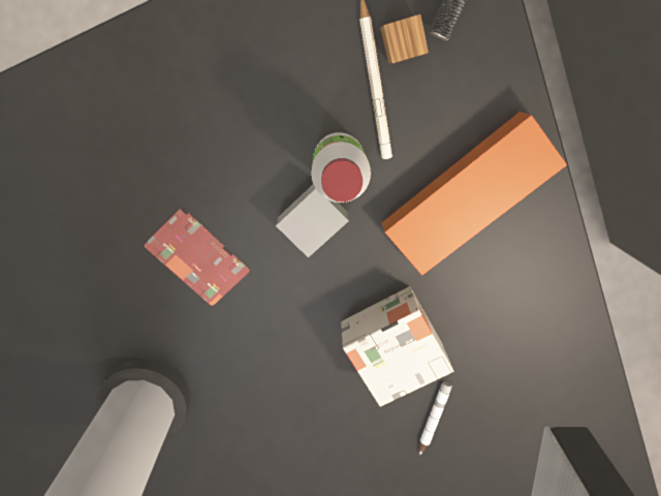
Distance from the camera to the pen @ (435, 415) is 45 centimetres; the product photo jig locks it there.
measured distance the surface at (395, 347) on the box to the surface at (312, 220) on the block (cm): 11
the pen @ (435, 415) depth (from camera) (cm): 45
